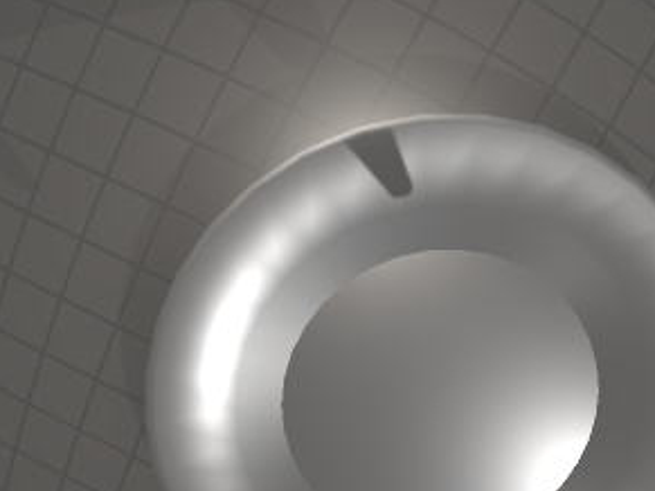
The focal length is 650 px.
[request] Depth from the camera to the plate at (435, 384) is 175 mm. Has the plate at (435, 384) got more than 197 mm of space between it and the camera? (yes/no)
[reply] No.
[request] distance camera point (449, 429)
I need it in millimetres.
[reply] 177
